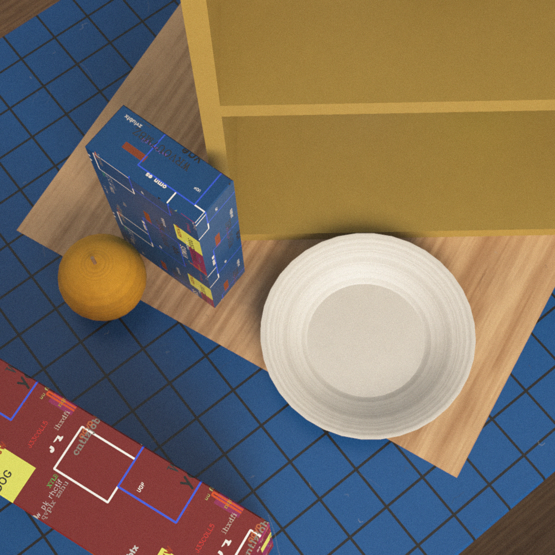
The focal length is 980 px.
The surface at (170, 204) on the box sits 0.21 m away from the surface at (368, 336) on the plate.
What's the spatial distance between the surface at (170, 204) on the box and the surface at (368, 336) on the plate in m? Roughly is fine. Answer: 0.21 m
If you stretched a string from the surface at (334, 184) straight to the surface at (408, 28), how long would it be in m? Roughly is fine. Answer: 0.2 m
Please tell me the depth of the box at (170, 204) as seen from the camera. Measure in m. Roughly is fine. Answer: 0.6 m
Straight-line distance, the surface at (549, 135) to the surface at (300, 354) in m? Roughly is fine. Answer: 0.27 m
